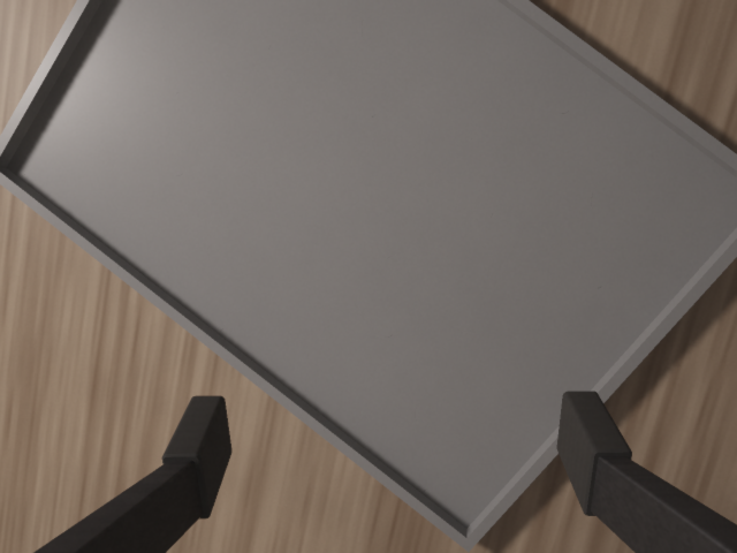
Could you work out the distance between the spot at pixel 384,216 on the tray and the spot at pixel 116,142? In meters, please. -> ~0.131 meters
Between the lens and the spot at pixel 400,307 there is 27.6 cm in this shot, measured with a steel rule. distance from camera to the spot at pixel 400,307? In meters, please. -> The camera is 0.276 meters from the spot at pixel 400,307.
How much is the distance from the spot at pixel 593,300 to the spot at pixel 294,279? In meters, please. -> I get 0.133 meters.
